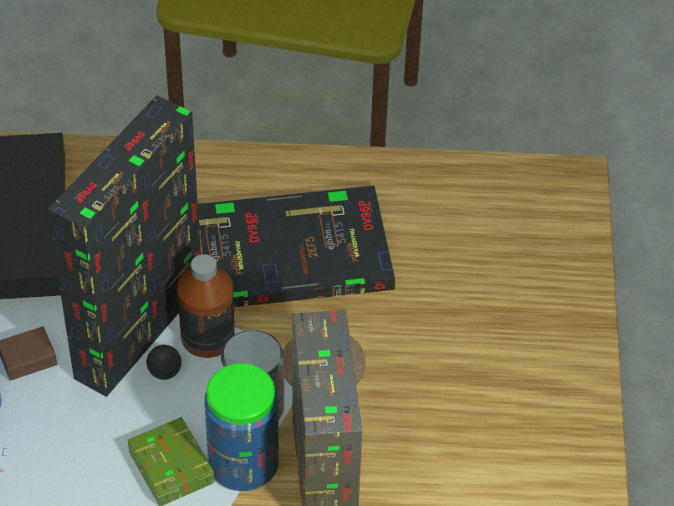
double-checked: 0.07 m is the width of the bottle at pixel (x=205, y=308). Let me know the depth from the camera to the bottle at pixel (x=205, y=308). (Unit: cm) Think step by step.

Actual size = 7.0 cm, as given
Edge pixels: (178, 307), (234, 304)
Size in the image = sqrt((234 - 178)^2 + (307 - 304)^2) = 56 px
Focal length ≈ 1890 px
Depth = focal length * actual size / size in the image = 1890 * 7.0 / 56 = 236.2 cm
